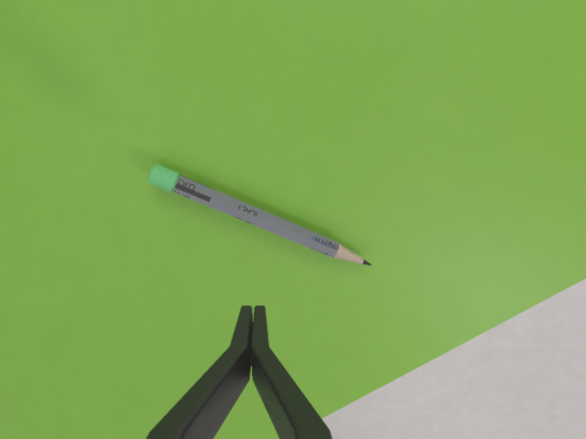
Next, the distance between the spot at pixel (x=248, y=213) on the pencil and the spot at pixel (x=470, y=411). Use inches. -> 88.4 in.
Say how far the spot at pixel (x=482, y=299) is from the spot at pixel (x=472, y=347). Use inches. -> 66.3 in.
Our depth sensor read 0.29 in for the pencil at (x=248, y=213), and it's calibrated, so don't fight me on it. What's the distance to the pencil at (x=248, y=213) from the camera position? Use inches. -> Roughly 7.1 in. The 0.29 in figure must have the wrong number or unit.
